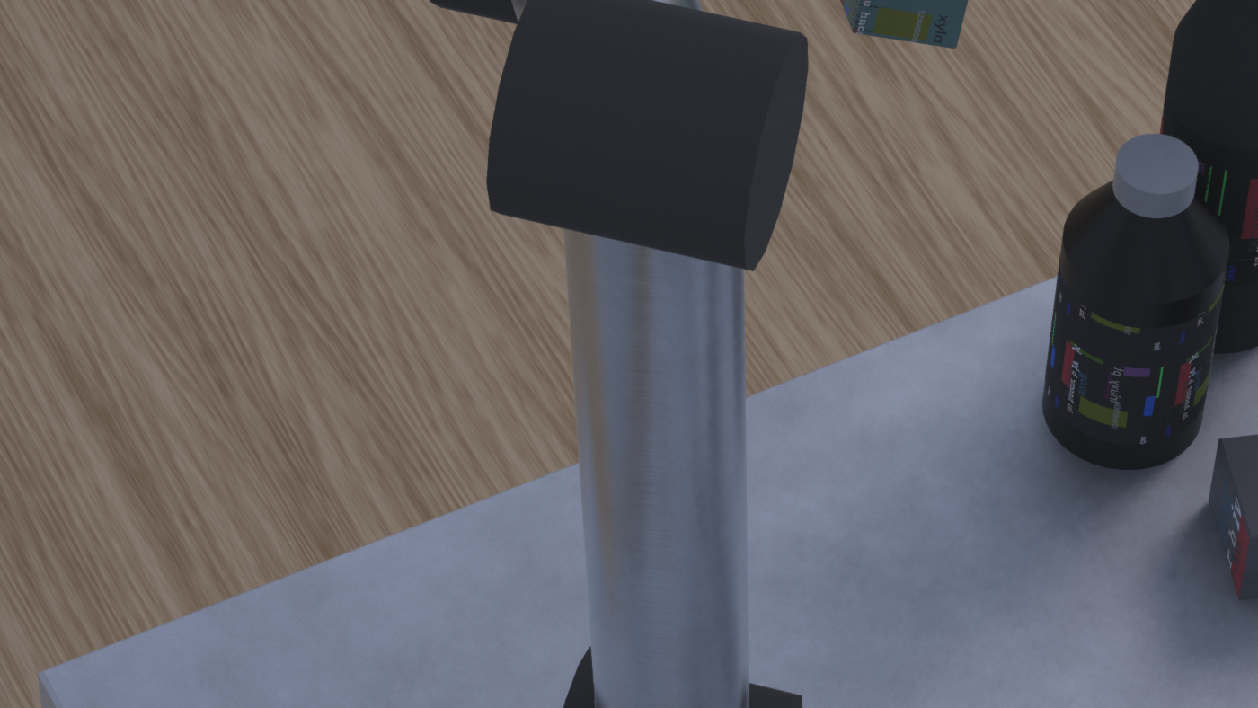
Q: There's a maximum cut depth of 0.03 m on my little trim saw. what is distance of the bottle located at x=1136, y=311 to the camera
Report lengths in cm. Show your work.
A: True size ≈ 6.1 cm
Edge pixels: (1055, 289), (1218, 313)
Apparent size = sqrt((1218 - 1055)^2 + (313 - 289)^2) = 165 px
Focal length ≈ 4900 px
Distance = focal length * true size / apparent size = 4900 * 6.1 / 165 = 181.2 cm
